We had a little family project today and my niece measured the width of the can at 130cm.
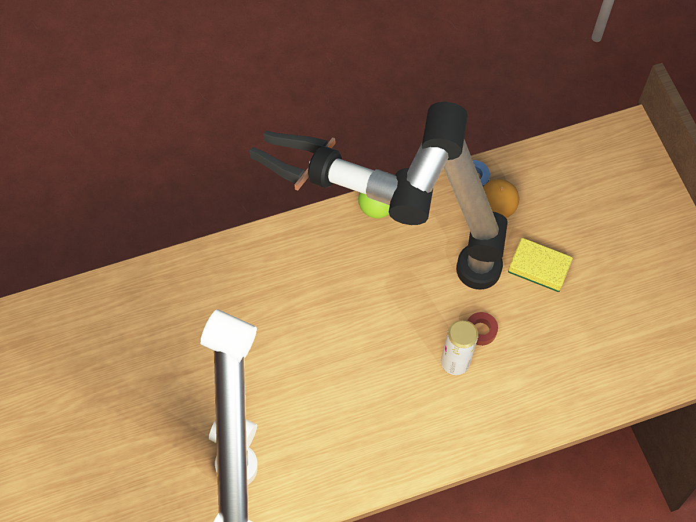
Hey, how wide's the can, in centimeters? It looks closer to 5cm, so I'd double-check that 130cm.
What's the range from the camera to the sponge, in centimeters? ~271cm
